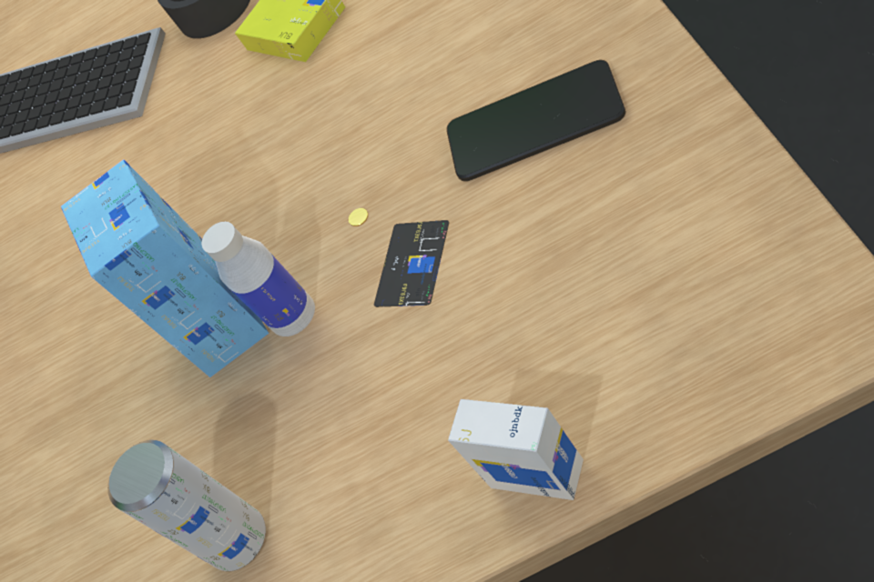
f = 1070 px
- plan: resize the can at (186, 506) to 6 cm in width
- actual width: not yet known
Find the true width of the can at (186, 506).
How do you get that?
Distance ≈ 76.2 cm
Edges: (168, 538), (207, 474)
Apparent size = √((207 − 168)² + (538 − 474)²) = 75 px
Physical size = distance × apparent size / focal length = 76.2 × 75 / 1070 = 5.3 cm
